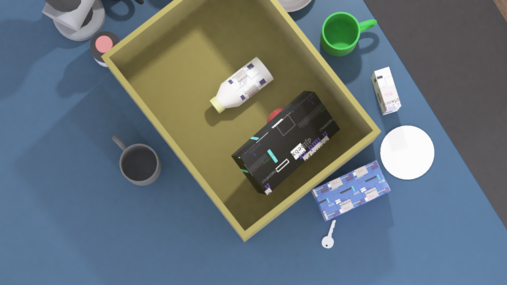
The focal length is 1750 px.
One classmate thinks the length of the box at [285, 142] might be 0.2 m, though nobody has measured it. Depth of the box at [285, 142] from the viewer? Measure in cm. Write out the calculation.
Actual size: about 19.1 cm
Endpoints: (246, 177), (325, 107)
Apparent size = sqrt((325 - 246)^2 + (177 - 107)^2) = 106 px
Depth = focal length * actual size / apparent size = 1750 * 19.1 / 106 = 315.3 cm
